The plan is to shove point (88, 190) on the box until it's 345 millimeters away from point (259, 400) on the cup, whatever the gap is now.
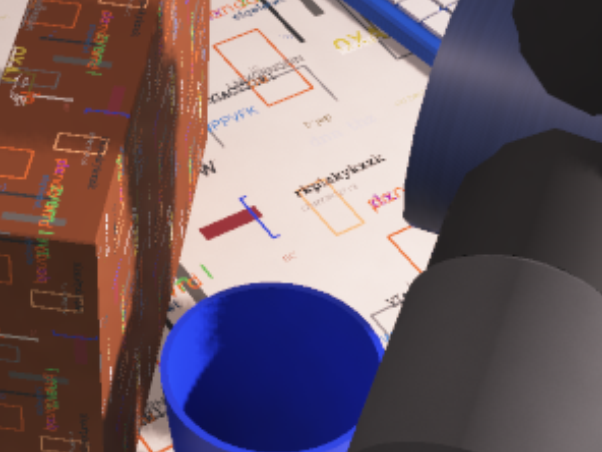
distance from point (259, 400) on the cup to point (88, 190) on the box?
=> About 165 millimeters
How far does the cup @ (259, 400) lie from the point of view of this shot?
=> About 813 millimeters
